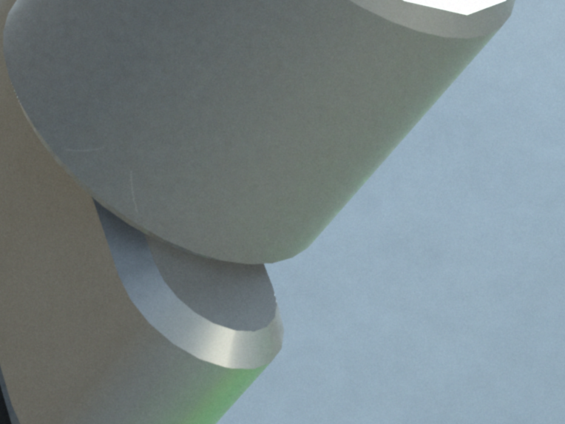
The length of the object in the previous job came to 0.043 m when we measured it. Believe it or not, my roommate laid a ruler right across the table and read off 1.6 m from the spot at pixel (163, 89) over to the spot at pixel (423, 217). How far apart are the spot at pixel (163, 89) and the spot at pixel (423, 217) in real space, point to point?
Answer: 1.6 m
